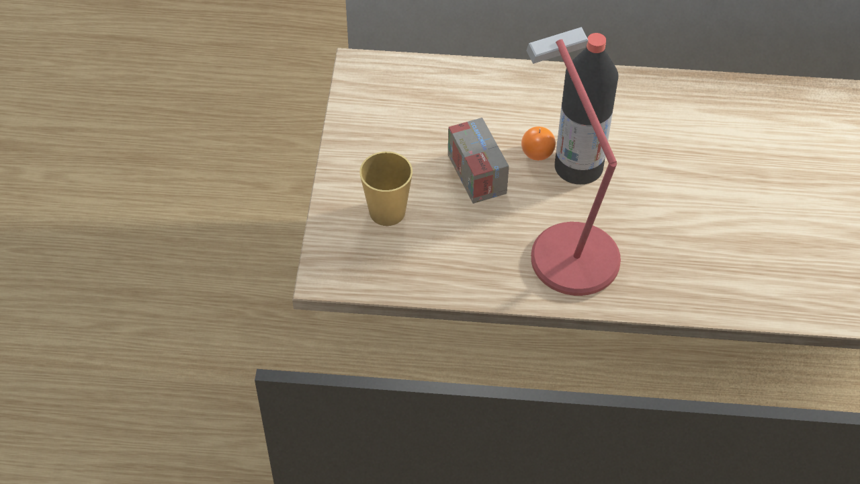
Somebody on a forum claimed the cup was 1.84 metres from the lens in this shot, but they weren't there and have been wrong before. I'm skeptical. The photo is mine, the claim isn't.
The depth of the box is 2.31 metres.
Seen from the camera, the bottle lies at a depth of 2.27 metres.
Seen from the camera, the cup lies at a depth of 2.32 metres.
